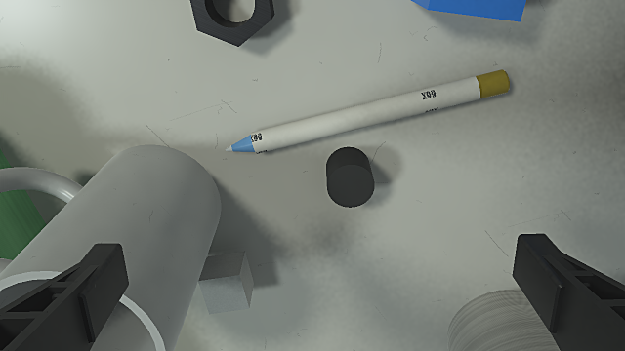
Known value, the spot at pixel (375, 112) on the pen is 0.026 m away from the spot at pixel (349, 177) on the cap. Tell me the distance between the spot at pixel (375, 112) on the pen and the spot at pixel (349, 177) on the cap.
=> 0.026 m.
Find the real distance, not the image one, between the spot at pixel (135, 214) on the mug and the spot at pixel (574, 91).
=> 0.164 m.
